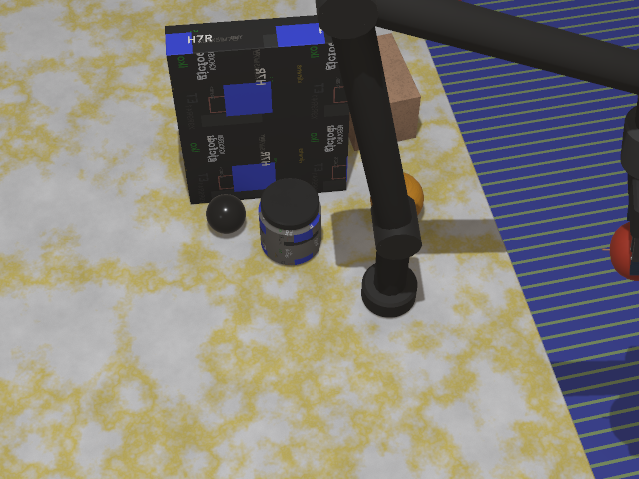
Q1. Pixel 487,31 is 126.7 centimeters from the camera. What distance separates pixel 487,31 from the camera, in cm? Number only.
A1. 126.7

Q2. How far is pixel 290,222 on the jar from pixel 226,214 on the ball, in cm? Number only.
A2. 14.3

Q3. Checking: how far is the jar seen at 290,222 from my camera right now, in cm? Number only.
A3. 172.5

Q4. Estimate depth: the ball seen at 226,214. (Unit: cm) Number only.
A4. 181.1

